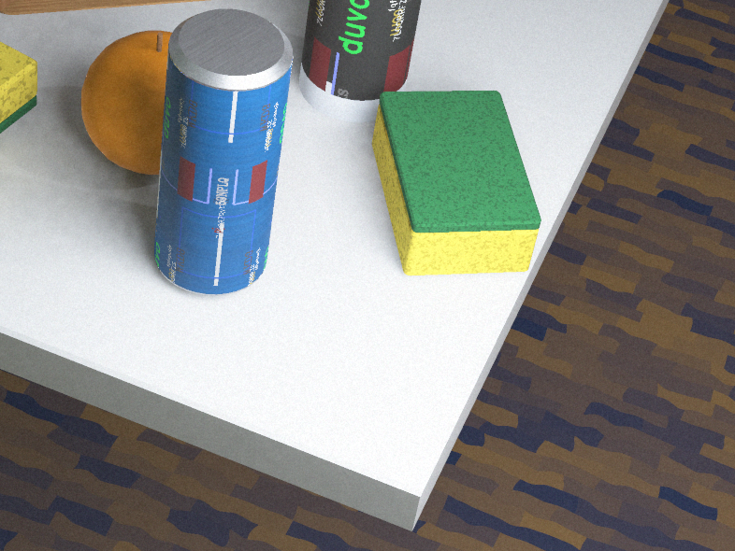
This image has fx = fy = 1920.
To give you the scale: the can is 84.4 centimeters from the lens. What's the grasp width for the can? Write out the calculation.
Depth = 84.4 cm (from the question)
Edges: (161, 146), (280, 157)
Size in pixels = √((280 - 161)² + (157 - 146)²) = 120 px
True size = depth × size in pixels / focal length = 84.4 × 120 / 1920 = 5.3 cm
